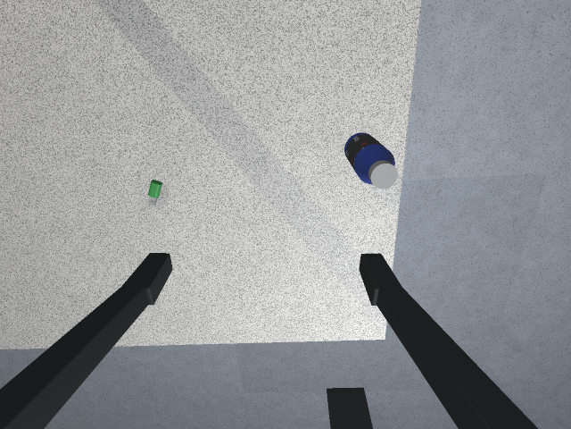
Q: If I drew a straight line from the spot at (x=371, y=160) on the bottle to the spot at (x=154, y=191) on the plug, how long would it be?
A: About 33.6 cm apart.
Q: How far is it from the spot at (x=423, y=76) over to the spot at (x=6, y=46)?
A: Roughly 116.8 cm in a straight line.
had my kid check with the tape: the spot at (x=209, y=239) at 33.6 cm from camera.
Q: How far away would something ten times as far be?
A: That would be 336 cm.
